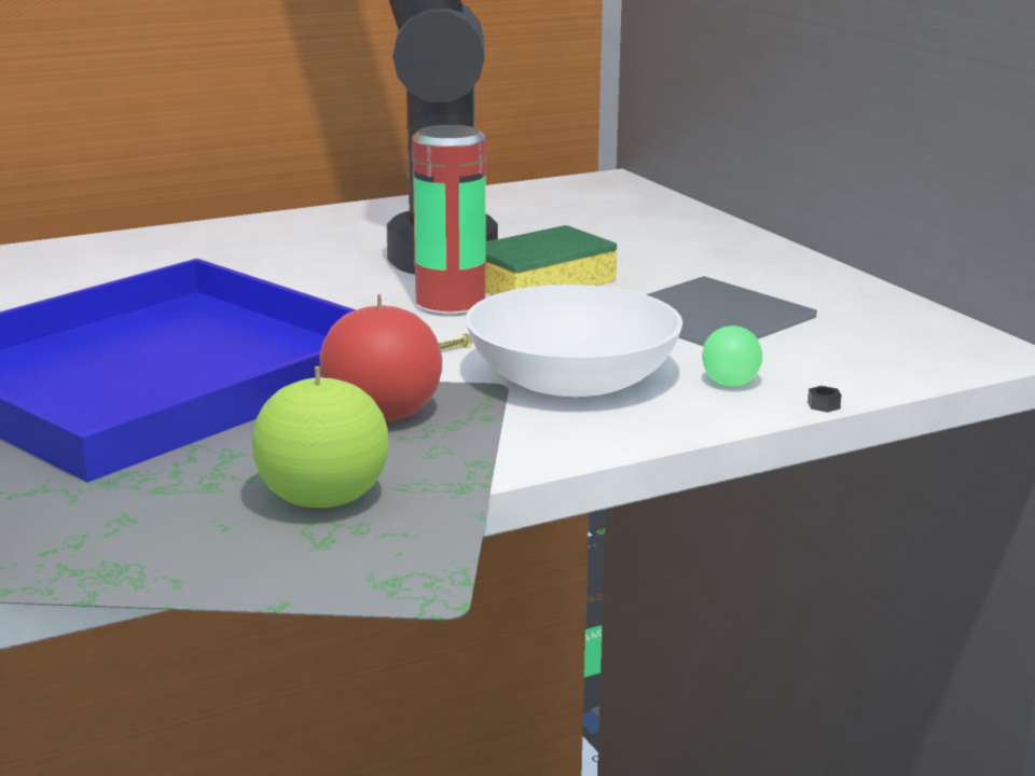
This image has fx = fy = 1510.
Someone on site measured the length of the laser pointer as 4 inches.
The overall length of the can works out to 5.4 inches.
